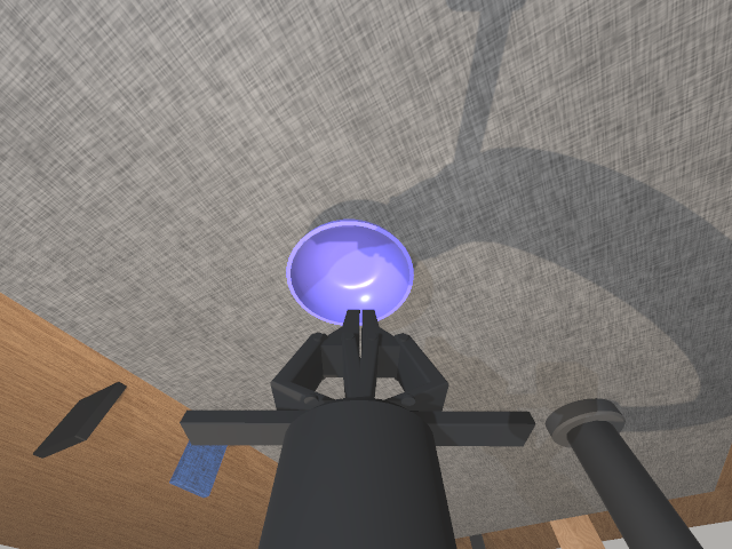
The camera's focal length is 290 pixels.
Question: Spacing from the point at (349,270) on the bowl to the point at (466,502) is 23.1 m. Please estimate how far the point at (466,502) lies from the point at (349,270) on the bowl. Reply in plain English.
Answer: Roughly 23.1 inches. The 23.1 m figure must have the wrong number or unit.

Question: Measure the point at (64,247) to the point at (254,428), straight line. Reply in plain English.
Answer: Roughly 9.8 inches in a straight line.

